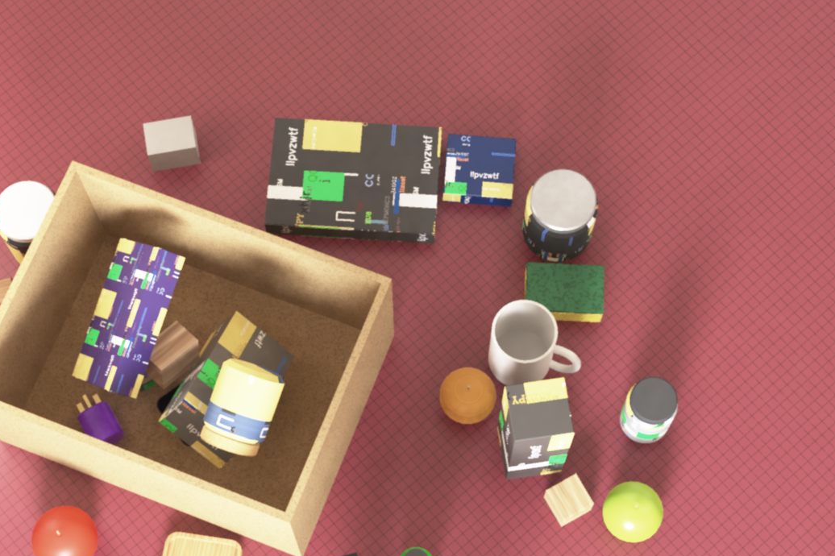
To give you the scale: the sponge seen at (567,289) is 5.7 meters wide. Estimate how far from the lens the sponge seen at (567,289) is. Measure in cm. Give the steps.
5.7 meters can't be right, so I'll go by the picture.
True size ≈ 9.7 cm
Opposite edges: (525, 290), (603, 293)
Size in pixels = √((603 - 525)² + (293 - 290)²) = 78 px
Focal length ≈ 1770 px
Depth = focal length · true size / size in pixels = 1770 · 9.7 / 78 = 220.1 cm
